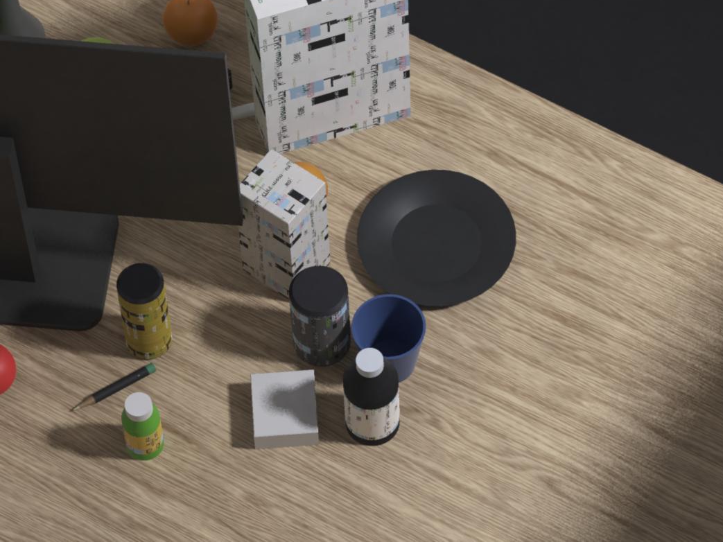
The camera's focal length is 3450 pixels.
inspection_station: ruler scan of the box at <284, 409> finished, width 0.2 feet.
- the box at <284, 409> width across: 0.2 feet.
